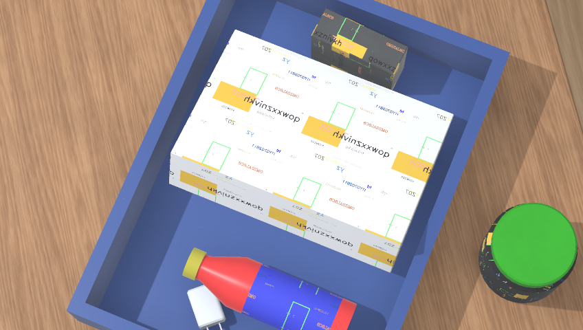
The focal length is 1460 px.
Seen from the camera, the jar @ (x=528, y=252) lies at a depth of 1.37m.
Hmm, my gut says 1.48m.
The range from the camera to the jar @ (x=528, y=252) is 1.37m.
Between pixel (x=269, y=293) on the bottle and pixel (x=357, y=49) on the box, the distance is 0.26m.
